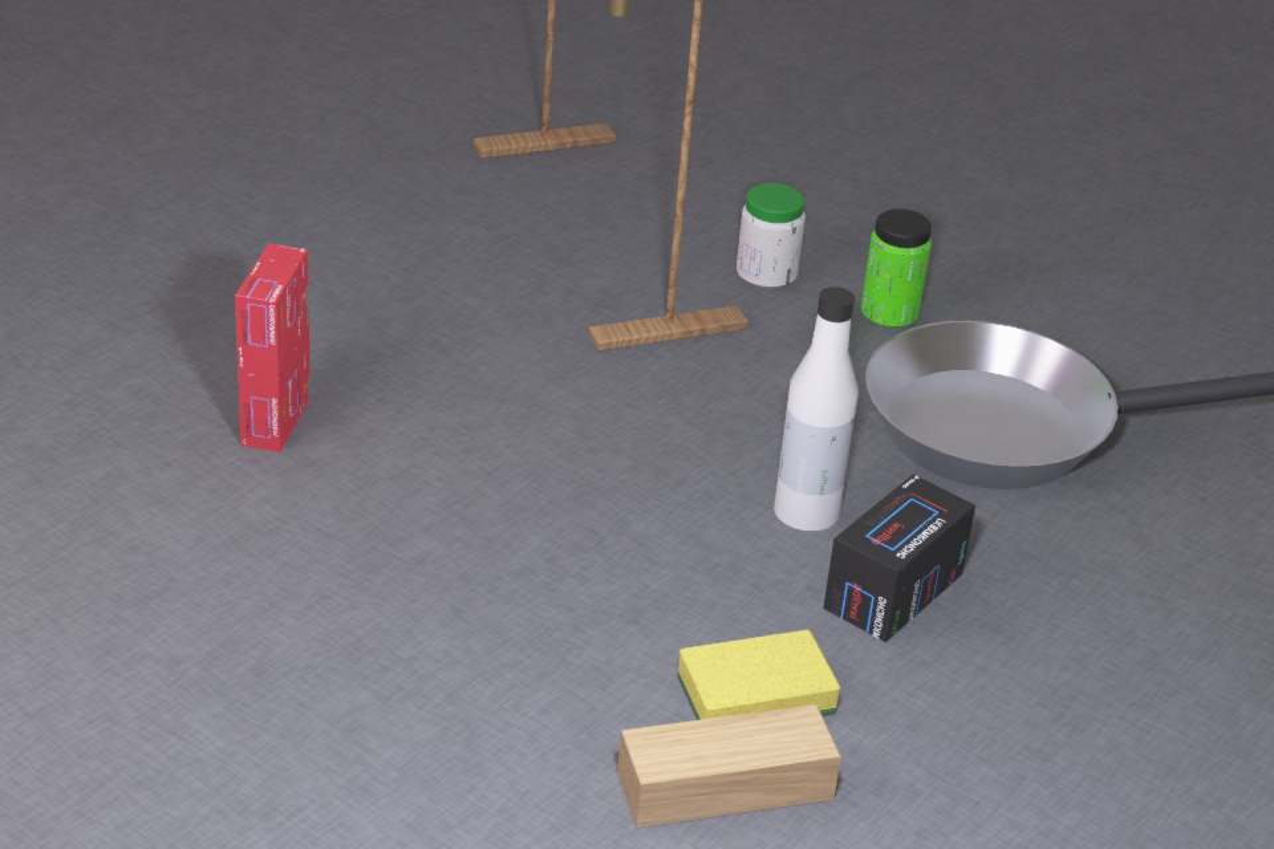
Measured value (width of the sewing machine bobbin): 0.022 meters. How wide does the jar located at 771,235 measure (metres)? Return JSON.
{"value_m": 0.06}

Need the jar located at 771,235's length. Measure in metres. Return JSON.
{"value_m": 0.11}

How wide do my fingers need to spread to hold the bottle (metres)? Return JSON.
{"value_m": 0.06}

